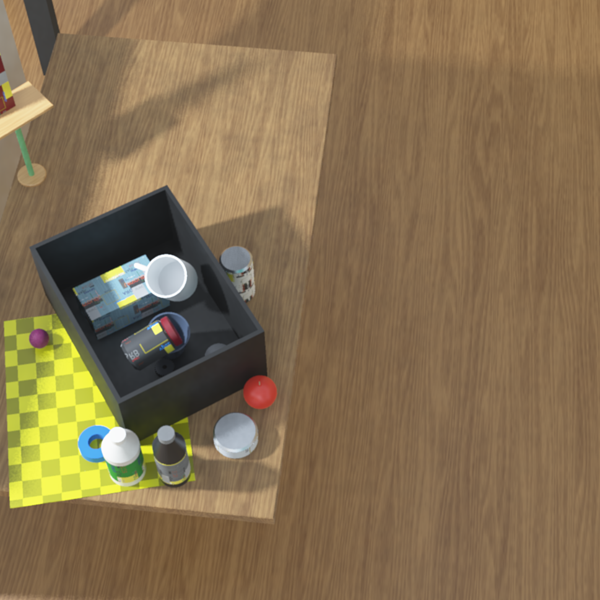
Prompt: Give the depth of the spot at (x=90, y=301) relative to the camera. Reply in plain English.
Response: 2.45 m or so.

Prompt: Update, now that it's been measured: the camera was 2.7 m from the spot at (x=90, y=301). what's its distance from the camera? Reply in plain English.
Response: The camera is 2.7 m from the spot at (x=90, y=301).

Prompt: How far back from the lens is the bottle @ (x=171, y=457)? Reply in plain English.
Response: The camera is 2.43 m from the bottle @ (x=171, y=457).

